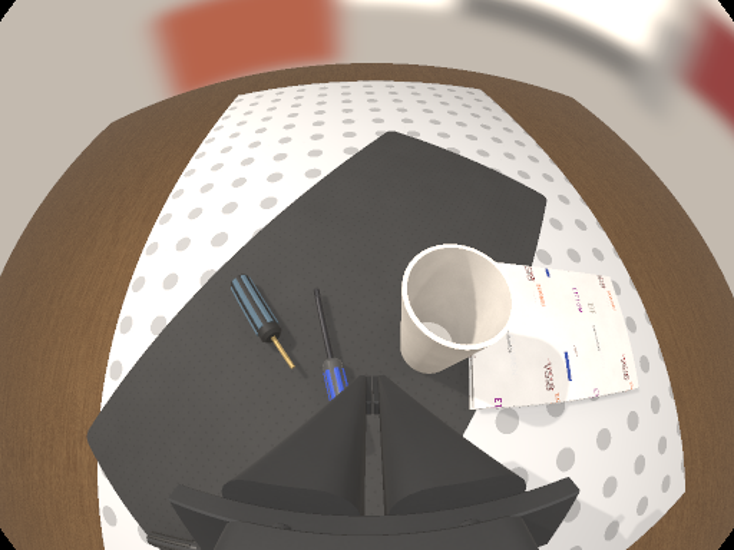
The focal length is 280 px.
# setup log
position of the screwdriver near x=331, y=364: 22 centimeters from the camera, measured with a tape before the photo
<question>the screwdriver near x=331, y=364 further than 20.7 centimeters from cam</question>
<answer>yes</answer>
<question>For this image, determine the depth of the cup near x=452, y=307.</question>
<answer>The cup near x=452, y=307 is at a depth of 22.8 centimeters.</answer>
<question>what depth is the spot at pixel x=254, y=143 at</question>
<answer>Relative to the camera, the spot at pixel x=254, y=143 sits at a depth of 44.9 centimeters.</answer>
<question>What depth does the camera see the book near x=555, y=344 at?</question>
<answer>The distance between the lens and the book near x=555, y=344 is 23.3 centimeters.</answer>
